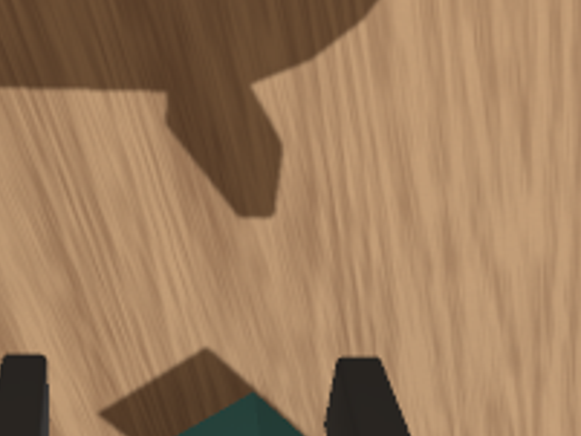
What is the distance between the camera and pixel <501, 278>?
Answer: 6.1 in
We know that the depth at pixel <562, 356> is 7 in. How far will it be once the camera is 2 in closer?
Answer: 5 in
